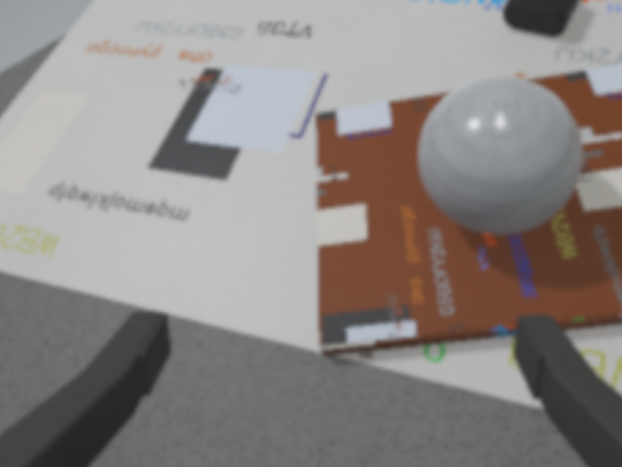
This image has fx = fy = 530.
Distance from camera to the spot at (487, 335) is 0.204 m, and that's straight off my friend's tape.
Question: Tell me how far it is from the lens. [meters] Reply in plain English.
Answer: Using the given value, 0.204 m.

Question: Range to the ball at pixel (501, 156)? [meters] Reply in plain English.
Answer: The depth is 0.168 m.

